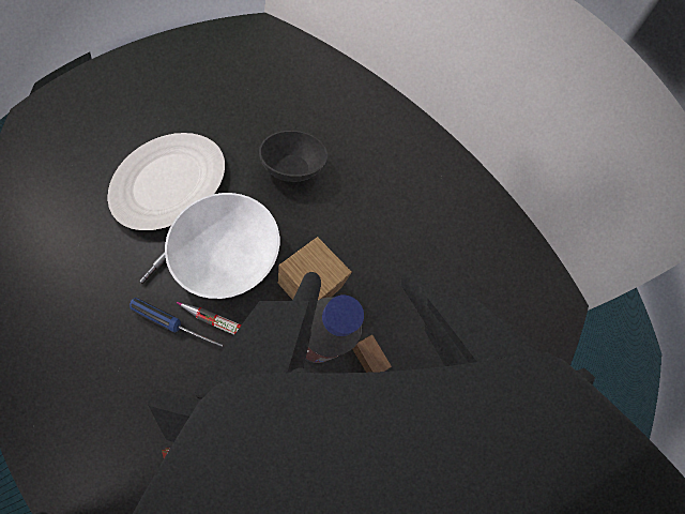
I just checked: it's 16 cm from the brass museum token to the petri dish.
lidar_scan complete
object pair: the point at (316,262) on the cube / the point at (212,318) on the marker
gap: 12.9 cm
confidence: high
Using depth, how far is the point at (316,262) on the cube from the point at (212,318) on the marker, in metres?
It's 0.129 metres, as stated.

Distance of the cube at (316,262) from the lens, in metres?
The depth is 0.28 metres.

